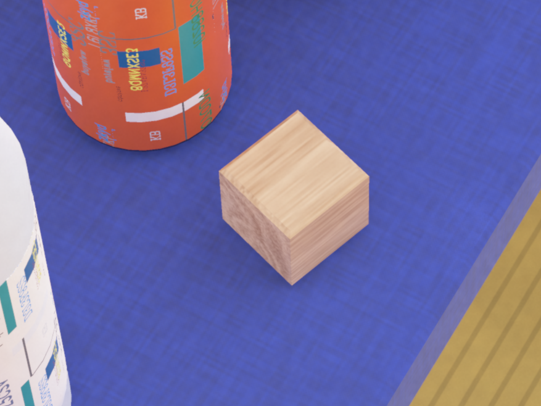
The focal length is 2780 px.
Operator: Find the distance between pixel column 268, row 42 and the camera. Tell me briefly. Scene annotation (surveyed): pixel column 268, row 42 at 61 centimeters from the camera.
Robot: 61 centimeters, as you mentioned.
